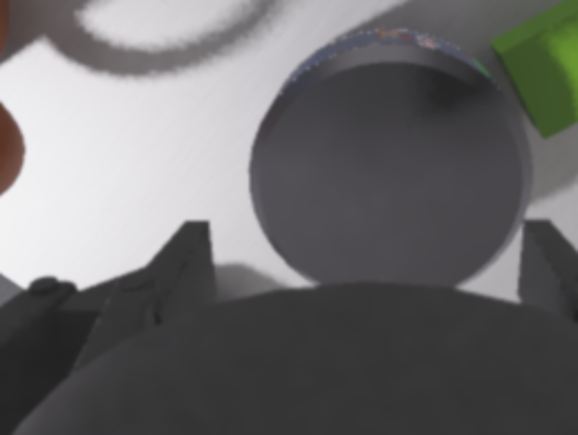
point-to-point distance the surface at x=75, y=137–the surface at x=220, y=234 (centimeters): 6.1
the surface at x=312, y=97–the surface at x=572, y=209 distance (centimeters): 10.9
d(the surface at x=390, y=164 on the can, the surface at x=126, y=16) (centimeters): 9.9
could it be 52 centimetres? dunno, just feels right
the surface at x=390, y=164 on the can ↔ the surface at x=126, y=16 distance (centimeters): 9.9
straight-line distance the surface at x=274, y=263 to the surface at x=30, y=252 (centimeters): 9.2
